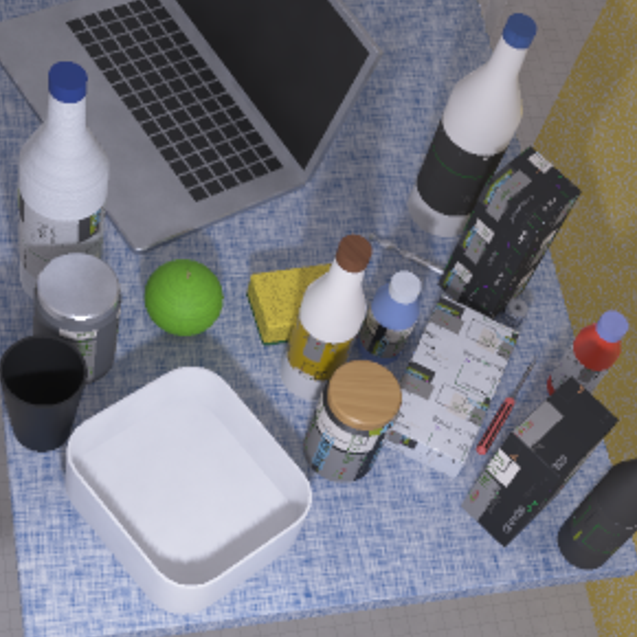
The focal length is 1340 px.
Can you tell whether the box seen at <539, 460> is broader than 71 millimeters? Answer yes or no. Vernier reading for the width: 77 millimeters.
yes

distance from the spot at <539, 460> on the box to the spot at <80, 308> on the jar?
around 487 millimeters

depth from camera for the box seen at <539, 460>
around 1384 millimeters

